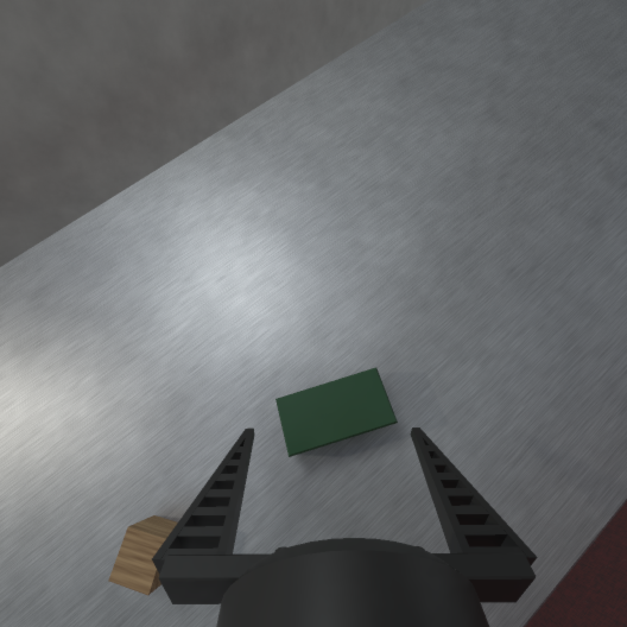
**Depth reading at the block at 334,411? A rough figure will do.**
8 inches.

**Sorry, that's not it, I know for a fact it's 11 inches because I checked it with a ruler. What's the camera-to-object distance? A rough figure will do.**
11 inches.

